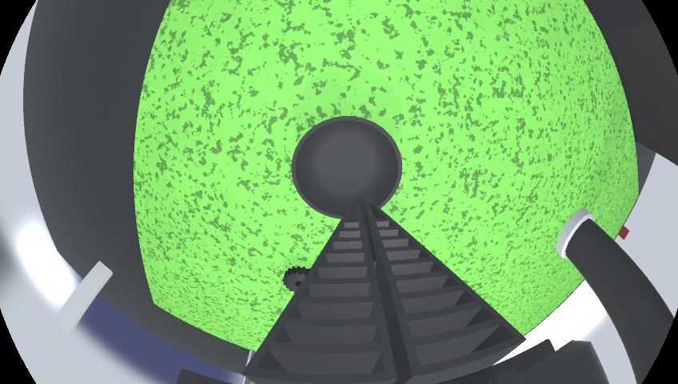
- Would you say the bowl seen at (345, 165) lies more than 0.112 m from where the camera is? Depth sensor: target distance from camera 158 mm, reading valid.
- yes
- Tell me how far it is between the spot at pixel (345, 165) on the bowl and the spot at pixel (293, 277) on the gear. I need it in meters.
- 0.122 m
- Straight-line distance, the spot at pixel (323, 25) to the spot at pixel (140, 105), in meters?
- 0.172 m
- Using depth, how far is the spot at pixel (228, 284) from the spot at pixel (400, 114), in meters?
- 0.256 m
